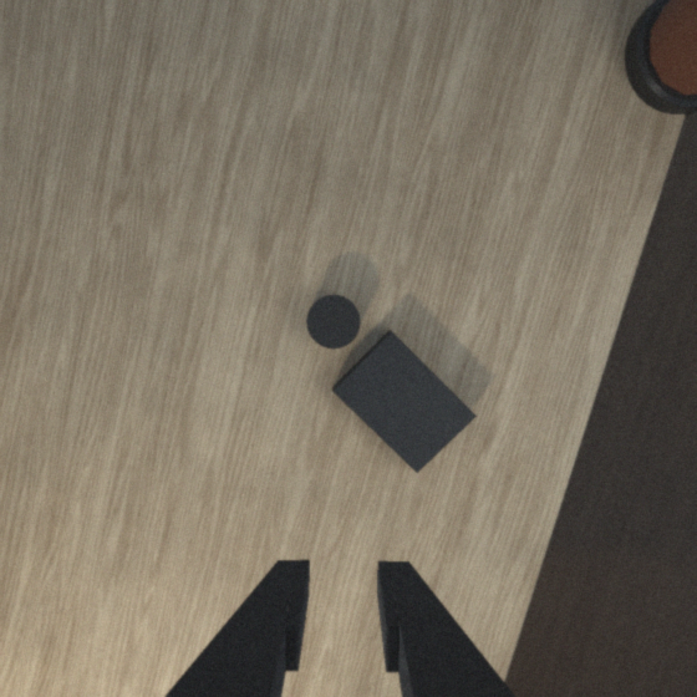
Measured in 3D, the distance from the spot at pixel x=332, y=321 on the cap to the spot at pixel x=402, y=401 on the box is 0.085 m.
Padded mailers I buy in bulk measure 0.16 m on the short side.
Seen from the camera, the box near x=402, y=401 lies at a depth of 0.408 m.
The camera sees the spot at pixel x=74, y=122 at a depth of 0.401 m.
